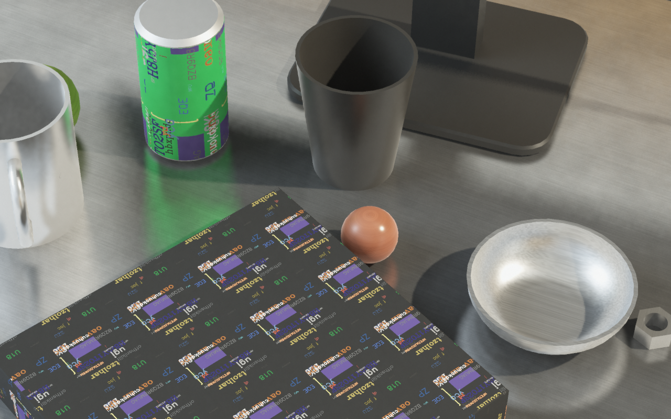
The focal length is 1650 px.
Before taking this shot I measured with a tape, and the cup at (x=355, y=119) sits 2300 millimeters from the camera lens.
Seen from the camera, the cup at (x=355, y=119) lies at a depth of 2300 millimeters.
